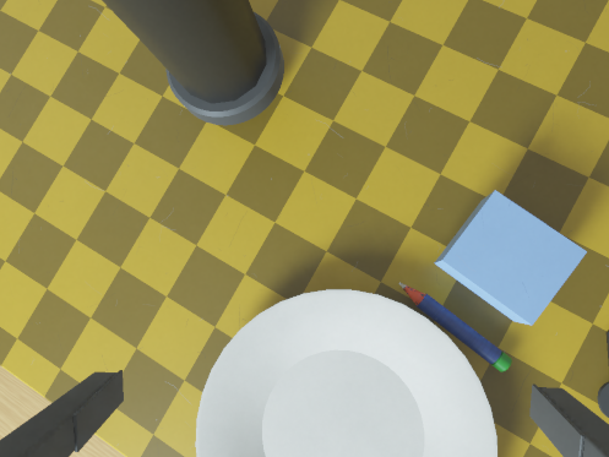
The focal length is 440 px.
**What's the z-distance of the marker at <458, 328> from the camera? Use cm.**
29cm

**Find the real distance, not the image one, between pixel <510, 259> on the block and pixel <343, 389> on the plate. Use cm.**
14cm

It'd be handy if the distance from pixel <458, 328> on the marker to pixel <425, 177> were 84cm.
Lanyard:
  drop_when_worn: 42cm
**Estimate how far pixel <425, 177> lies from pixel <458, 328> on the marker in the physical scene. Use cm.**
11cm

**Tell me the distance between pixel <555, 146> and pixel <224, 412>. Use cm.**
30cm

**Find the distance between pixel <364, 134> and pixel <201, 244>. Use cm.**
15cm

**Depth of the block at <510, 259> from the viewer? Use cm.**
27cm

